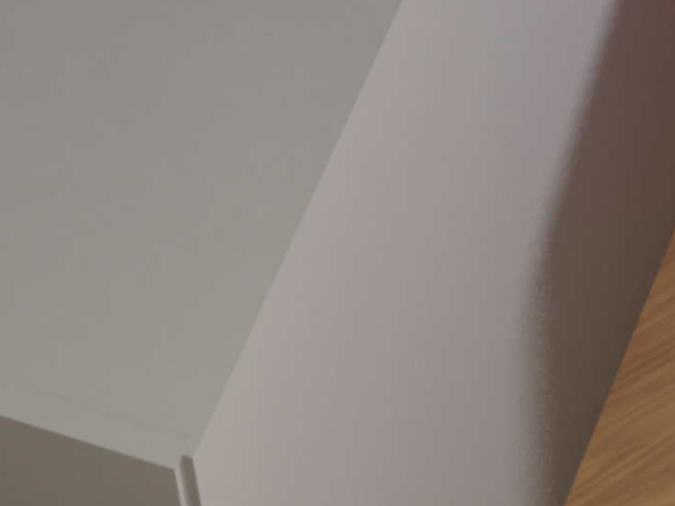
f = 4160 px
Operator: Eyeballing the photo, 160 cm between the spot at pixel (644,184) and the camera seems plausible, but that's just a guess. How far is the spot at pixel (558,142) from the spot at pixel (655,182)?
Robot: Approx. 23 cm.
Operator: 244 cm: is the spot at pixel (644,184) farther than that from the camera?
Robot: No.
